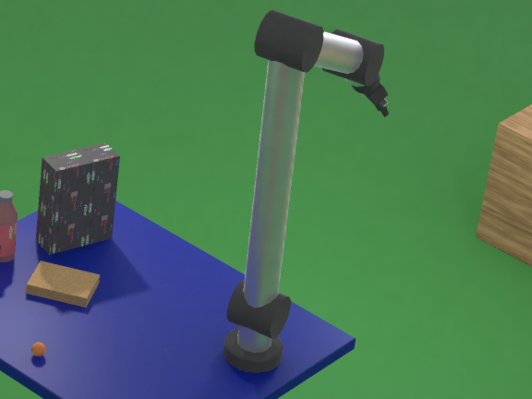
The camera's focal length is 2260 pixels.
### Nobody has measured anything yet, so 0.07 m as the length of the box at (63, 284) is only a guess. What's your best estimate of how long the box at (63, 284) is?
0.13 m

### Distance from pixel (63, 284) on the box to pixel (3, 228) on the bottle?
0.17 m

